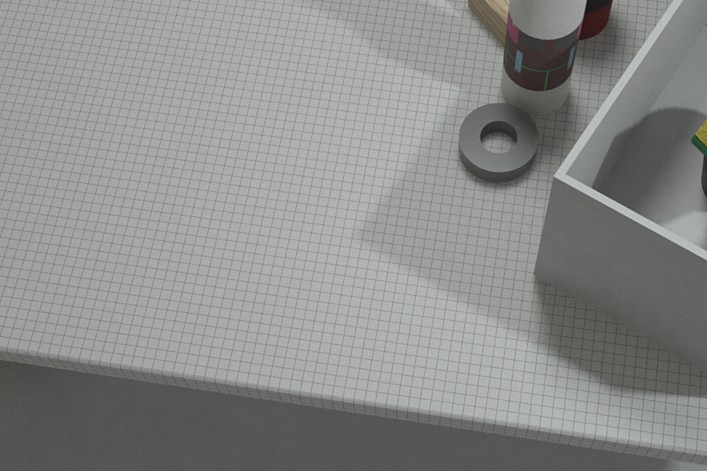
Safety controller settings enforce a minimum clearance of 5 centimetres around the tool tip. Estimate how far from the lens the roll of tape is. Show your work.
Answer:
Real size ≈ 6.7 cm
Opposite edges: (458, 142), (537, 142)
Size in pixels = 537 - 458 = 79 px
Focal length ≈ 1180 px
Depth = focal length * real size / size in pixels = 1180 * 6.7 / 79 = 100.1 cm
